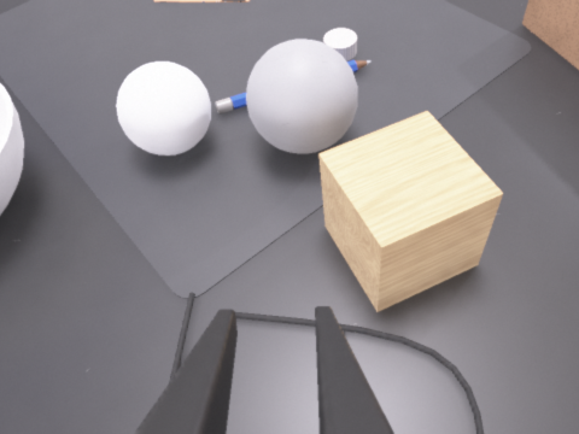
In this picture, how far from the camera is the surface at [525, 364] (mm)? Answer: The camera sees the surface at [525, 364] at a depth of 242mm.
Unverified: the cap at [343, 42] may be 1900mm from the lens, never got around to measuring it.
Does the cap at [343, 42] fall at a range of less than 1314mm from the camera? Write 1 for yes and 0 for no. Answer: 1
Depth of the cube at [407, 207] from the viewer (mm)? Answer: Relative to the camera, the cube at [407, 207] sits at a depth of 227mm.
